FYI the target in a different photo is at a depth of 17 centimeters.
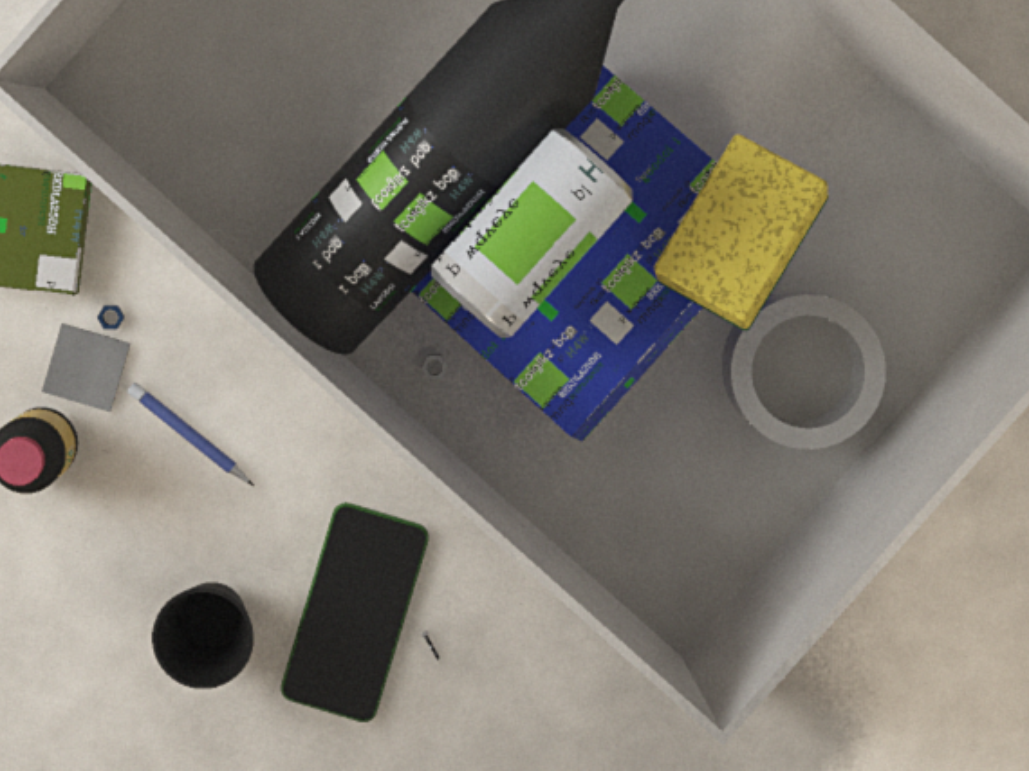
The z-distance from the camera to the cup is 168 centimeters.
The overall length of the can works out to 12 centimeters.
